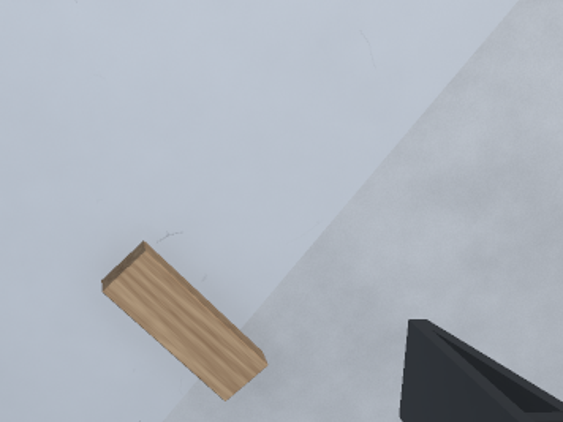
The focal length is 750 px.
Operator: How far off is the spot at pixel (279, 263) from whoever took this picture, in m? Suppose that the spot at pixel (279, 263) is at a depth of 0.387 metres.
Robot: 0.387 metres
